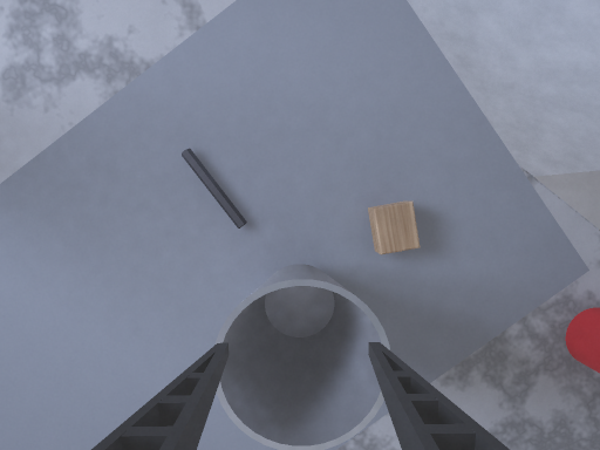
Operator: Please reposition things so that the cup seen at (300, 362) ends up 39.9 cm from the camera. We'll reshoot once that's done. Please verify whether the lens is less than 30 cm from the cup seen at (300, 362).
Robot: yes
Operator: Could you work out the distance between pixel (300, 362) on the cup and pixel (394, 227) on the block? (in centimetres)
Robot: 10.5
